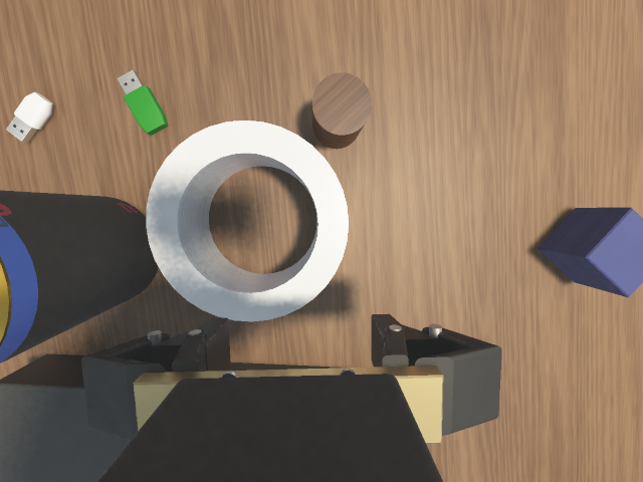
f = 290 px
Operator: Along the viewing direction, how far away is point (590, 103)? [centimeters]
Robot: 20.4 centimetres
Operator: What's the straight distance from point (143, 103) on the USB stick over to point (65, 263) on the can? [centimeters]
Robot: 11.7 centimetres
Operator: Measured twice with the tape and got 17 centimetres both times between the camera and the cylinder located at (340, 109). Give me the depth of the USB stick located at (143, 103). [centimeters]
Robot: 19.7 centimetres
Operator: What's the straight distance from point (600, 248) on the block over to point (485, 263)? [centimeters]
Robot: 6.5 centimetres
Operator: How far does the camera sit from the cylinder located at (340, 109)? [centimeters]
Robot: 17 centimetres
